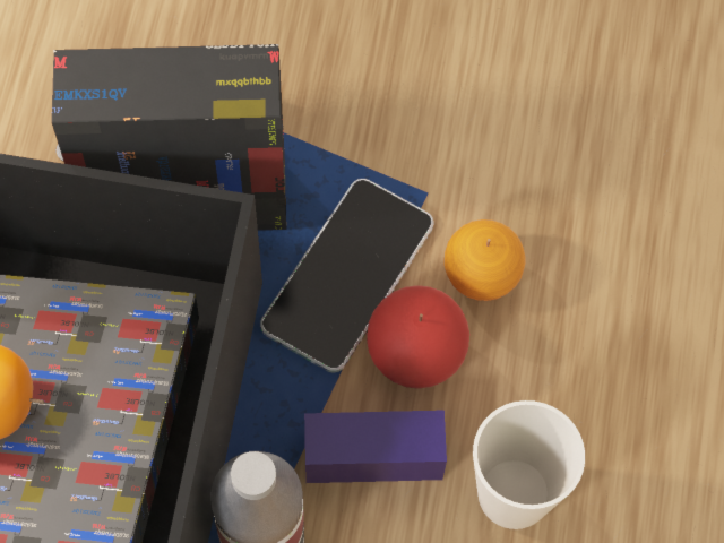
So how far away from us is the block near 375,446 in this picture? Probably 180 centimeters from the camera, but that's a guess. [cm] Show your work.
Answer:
True span ≈ 10.5 cm
Endpoints: (306, 448), (445, 445)
Span in the image = √((445 − 306)² + (448 − 445)²) = 139 px
Focal length ≈ 1740 px
Distance = focal length × true span / span in the image = 1740 × 10.5 / 139 = 131.4 cm
